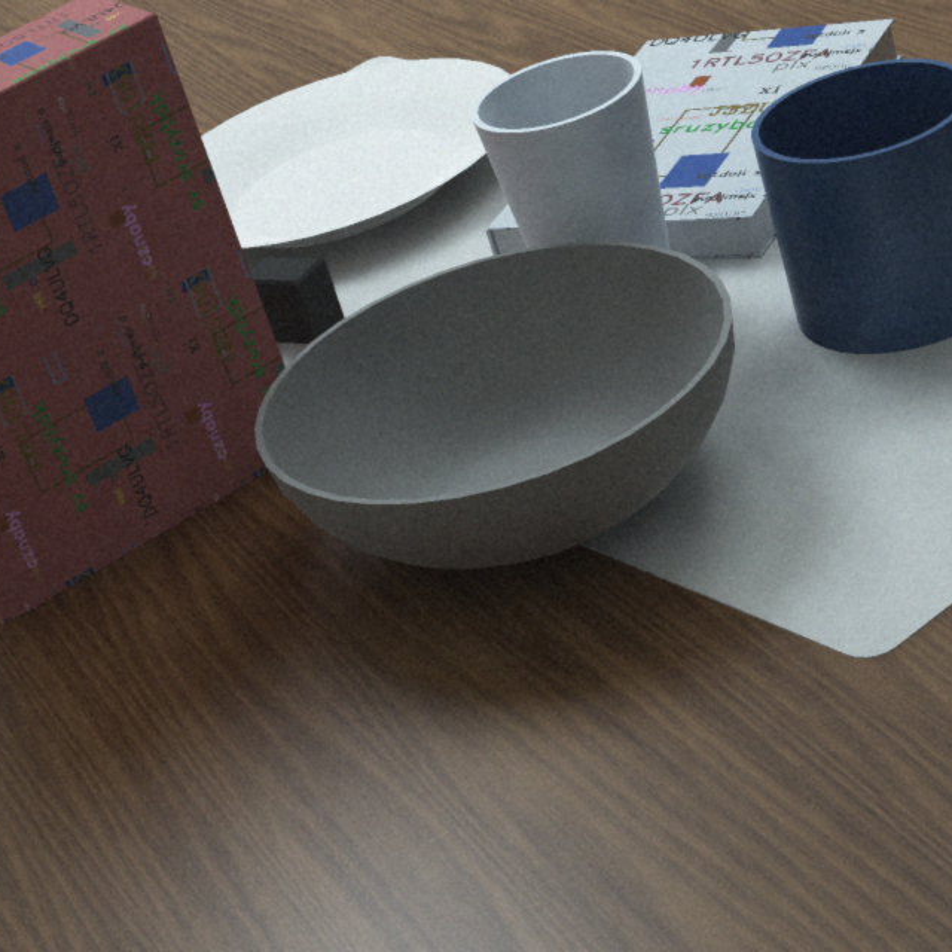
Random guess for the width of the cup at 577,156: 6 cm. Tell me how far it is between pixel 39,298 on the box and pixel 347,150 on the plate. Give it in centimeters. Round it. 38 cm
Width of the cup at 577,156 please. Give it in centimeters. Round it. 7 cm
